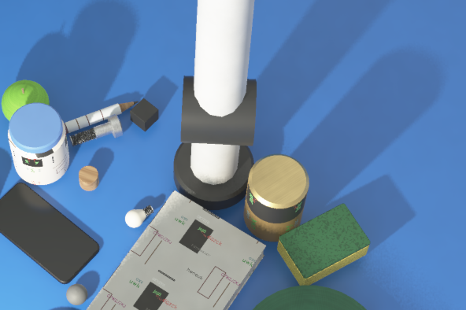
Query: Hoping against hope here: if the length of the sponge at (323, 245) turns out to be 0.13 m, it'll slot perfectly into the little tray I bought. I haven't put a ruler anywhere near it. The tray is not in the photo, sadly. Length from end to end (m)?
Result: 0.1
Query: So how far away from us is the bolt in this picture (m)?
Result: 1.67
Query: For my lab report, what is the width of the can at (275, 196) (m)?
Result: 0.07
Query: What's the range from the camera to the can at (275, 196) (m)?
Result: 1.53
